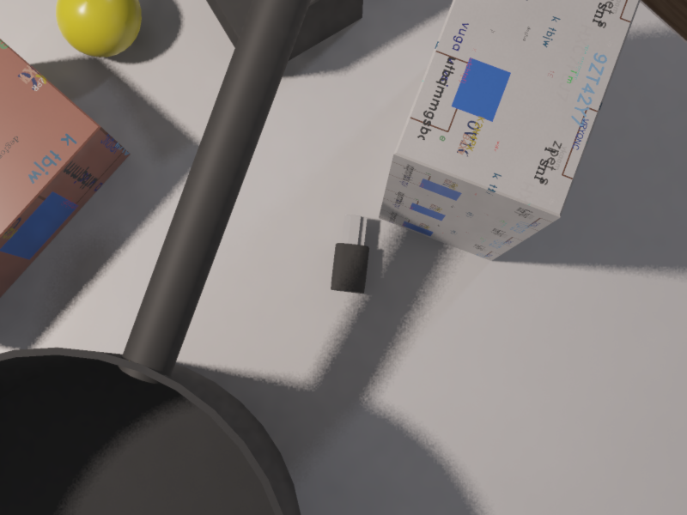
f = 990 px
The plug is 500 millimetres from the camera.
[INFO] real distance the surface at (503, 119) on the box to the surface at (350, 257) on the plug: 168 millimetres.
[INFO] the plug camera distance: 500 millimetres.
